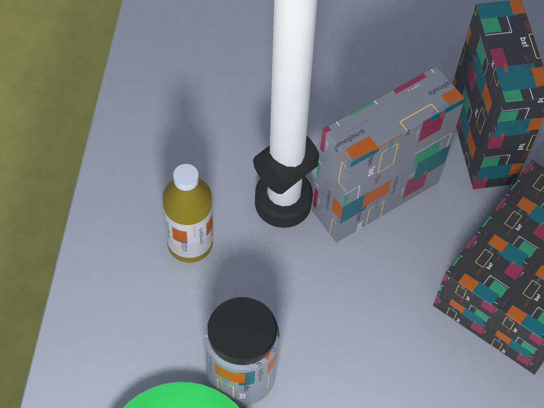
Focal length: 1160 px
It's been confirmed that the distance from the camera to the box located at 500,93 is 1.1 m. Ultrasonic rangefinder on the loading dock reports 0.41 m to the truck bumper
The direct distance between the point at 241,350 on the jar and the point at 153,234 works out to 0.23 m.
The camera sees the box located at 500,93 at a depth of 1.1 m.
